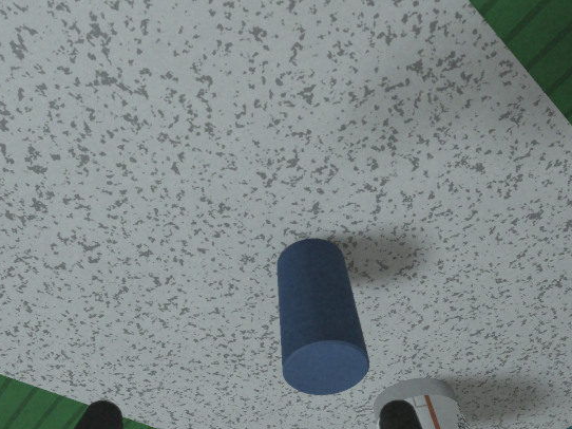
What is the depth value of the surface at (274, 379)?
Roughly 34.5 cm from the viewpoint.

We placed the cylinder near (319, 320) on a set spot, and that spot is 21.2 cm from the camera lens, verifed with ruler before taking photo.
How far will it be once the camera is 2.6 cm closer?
That comes to 18.6 cm.

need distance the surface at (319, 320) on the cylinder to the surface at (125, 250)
Straight line: 12.6 cm.

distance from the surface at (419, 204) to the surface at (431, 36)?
9.5 cm

